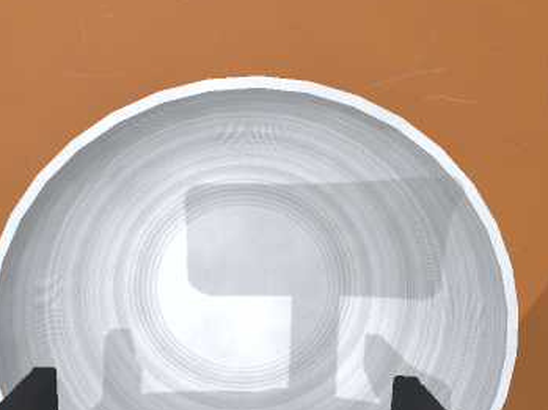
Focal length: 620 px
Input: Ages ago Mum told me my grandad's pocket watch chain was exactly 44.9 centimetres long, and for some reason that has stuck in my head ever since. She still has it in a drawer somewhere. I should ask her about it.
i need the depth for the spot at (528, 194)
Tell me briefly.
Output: The depth is 23.5 centimetres.
